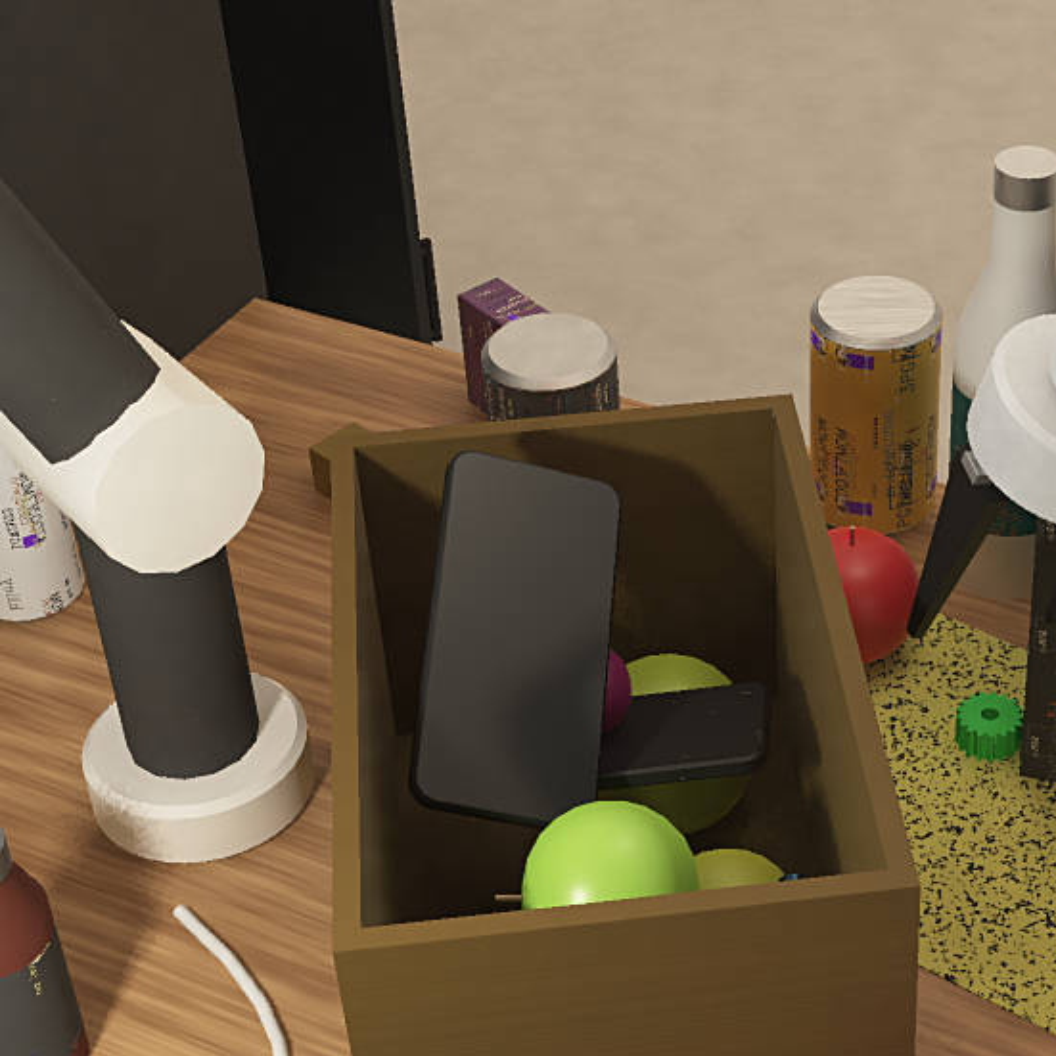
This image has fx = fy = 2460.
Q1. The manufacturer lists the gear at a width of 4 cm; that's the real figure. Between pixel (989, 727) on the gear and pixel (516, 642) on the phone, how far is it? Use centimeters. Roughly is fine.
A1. 33 cm

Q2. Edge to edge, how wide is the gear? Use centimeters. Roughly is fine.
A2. 4 cm

